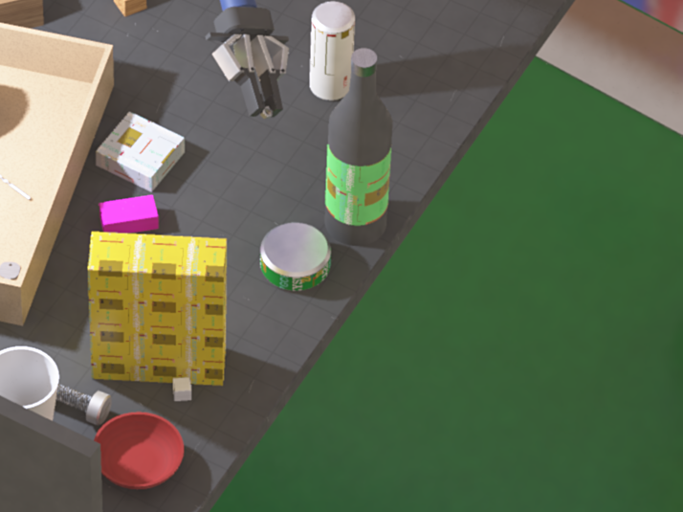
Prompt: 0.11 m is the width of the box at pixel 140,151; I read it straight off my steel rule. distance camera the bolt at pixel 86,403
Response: Roughly 5.38 m.

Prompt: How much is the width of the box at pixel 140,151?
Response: 0.11 m.

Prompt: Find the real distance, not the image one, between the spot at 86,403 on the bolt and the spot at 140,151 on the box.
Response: Roughly 0.49 m.

